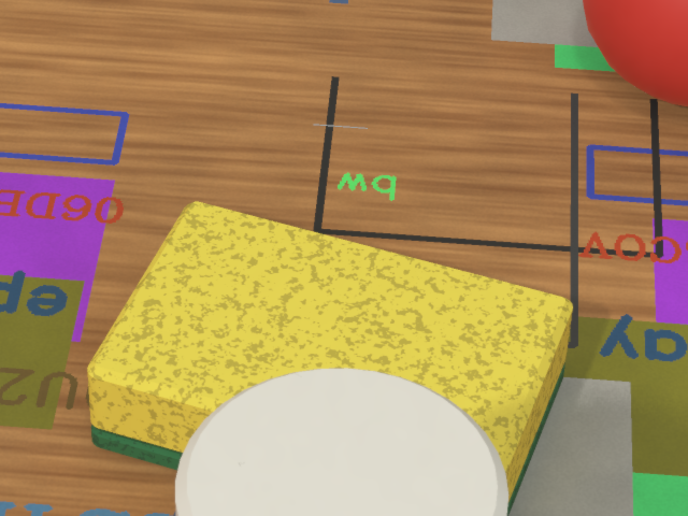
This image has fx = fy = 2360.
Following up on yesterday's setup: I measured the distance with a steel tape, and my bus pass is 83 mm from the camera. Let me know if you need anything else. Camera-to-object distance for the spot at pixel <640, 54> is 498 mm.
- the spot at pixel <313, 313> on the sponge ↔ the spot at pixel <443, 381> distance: 29 mm
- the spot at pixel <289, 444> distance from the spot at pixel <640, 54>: 212 mm
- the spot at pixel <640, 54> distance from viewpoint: 498 mm
